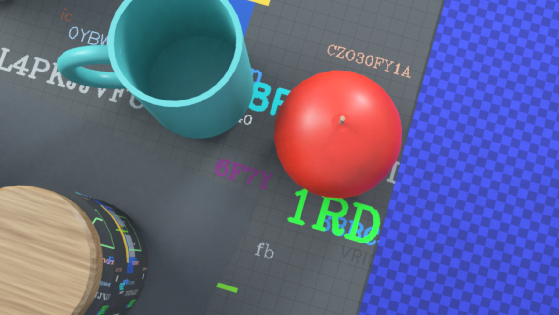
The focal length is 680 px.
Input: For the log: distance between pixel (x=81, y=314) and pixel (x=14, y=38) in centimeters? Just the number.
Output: 20.5
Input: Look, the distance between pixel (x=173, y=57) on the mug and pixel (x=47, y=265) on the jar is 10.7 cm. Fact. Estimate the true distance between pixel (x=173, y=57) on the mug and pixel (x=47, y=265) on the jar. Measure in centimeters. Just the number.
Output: 10.7
